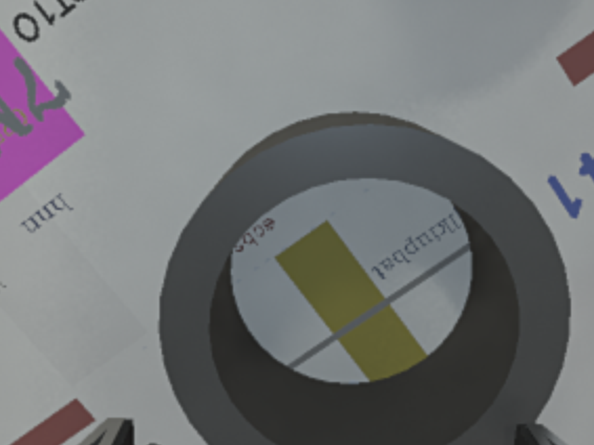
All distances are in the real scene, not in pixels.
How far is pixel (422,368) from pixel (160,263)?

9 cm

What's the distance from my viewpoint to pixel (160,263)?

20.6 cm

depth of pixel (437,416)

17.9 cm

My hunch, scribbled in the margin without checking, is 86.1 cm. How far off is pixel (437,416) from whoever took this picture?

17.9 cm

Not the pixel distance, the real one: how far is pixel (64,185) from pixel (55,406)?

7.5 cm

